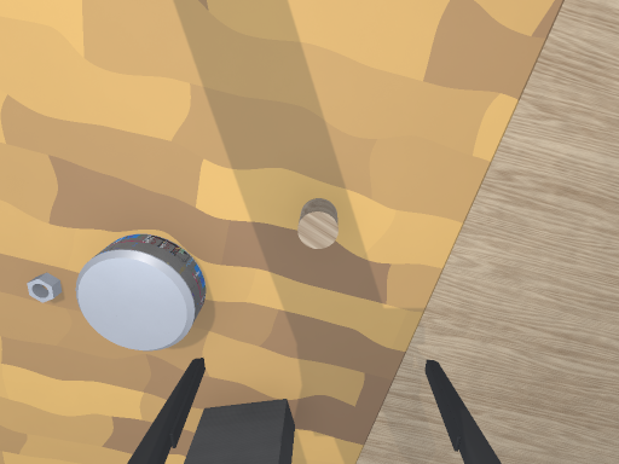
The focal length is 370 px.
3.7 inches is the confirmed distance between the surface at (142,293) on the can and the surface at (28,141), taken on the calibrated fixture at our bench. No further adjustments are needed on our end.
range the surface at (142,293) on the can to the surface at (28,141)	3.7 inches.
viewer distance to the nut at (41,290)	8.5 inches.
